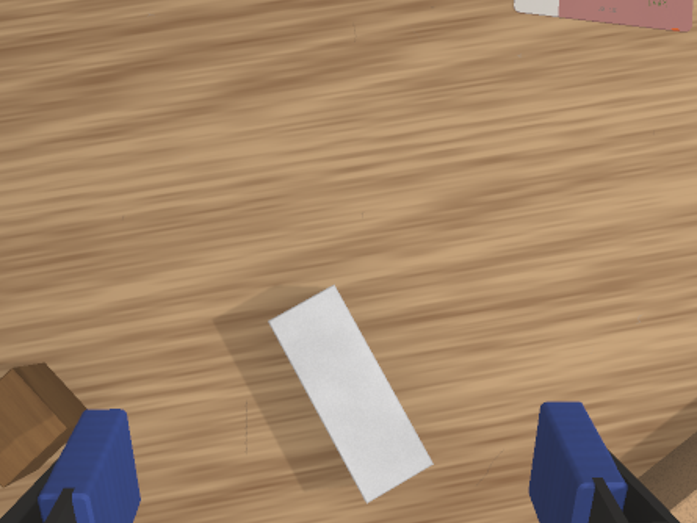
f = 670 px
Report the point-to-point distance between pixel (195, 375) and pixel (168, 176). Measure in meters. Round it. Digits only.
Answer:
0.09
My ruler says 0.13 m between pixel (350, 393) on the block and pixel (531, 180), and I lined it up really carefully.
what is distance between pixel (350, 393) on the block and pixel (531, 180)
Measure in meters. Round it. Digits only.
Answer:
0.13
